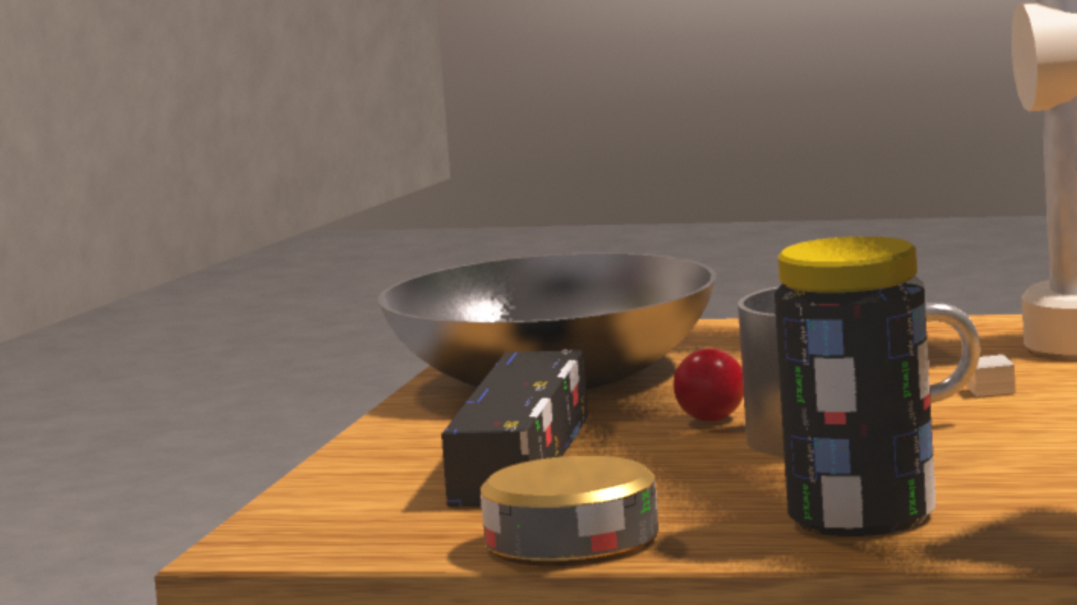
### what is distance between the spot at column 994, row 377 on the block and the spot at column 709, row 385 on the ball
0.16 m

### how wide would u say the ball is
0.04 m

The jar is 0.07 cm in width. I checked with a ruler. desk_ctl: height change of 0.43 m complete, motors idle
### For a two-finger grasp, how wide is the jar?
About 0.07 m, going by the photo. Is 0.07 cm a typo?

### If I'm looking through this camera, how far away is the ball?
2.14 m

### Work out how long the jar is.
0.14 m

